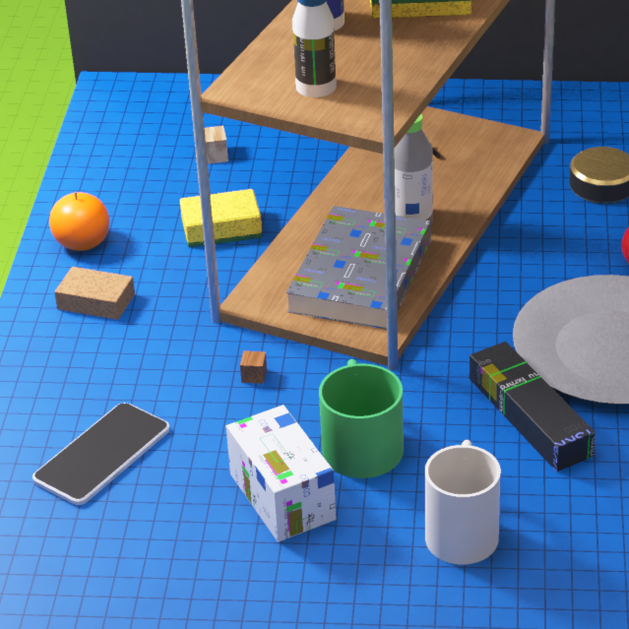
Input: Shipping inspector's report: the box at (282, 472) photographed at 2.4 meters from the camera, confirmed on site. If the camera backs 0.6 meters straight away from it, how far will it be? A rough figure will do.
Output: 3 meters.
